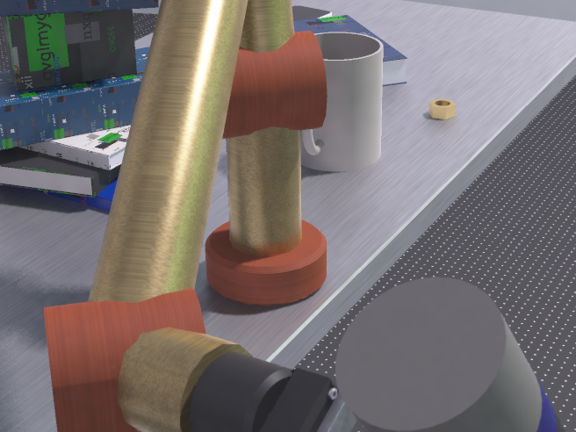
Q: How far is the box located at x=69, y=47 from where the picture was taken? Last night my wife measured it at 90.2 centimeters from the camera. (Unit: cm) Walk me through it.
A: Depth = 90.2 cm (given)
There's nothing to calculate: the depth is 90.2 cm.
